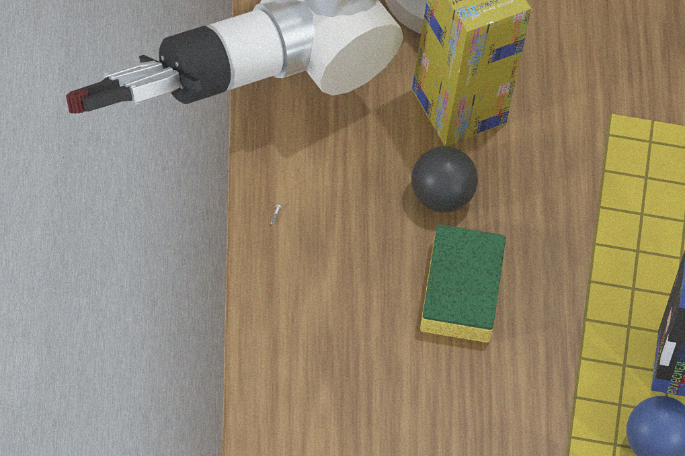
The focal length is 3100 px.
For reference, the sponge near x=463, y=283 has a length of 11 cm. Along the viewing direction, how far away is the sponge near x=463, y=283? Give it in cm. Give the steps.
Physical size ~ 11.0 cm (your figure)
Endpoints: (455, 336), (472, 230)
Size in pixels = sqrt((472 - 455)**2 + (336 - 230)**2) = 107 px
Depth = focal length * physical size / size in pixels = 3100 * 11.0 / 107 = 318.7 cm
